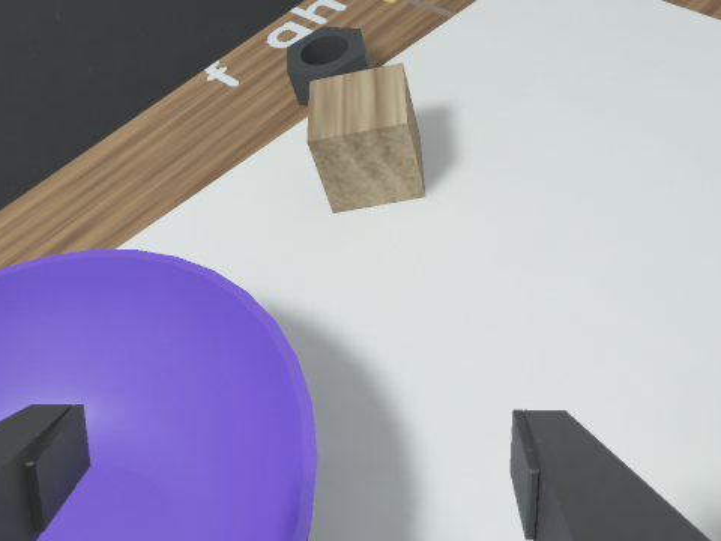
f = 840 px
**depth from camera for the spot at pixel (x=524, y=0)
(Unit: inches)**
About 14.4 inches.

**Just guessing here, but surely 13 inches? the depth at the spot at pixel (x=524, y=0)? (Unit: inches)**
About 14.4 inches.

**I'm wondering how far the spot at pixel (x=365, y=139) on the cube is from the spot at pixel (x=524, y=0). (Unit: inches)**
About 5.3 inches.

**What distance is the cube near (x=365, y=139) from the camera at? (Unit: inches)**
About 10.9 inches.

